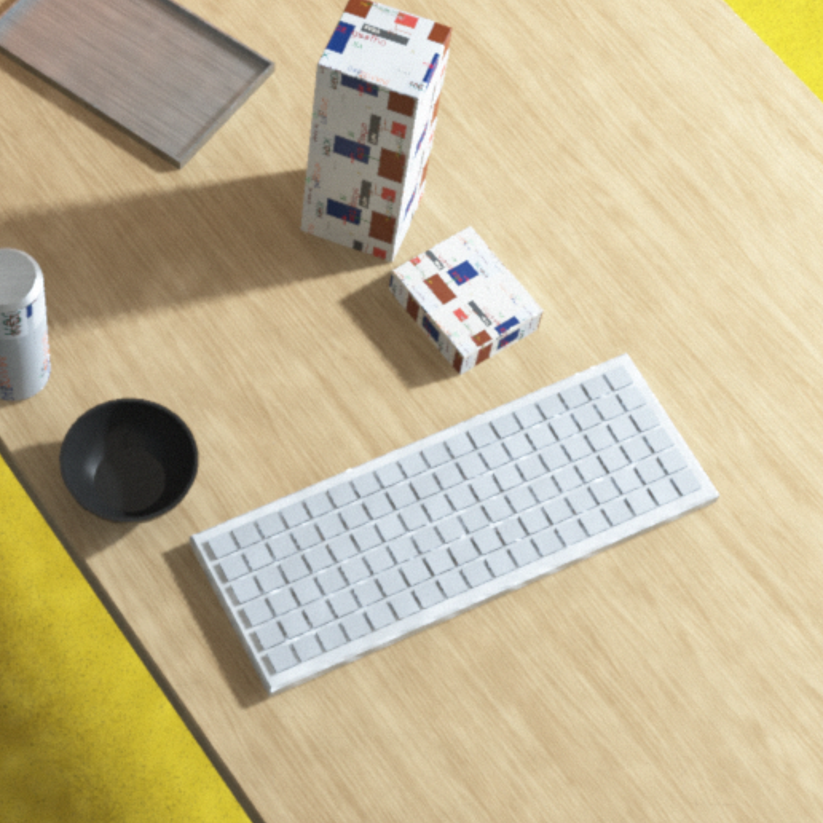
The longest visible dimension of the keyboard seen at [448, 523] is 0.36 meters.
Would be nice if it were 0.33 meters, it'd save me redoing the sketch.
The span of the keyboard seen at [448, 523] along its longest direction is 0.36 meters.
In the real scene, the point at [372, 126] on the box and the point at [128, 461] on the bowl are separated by 0.3 meters, point to point.
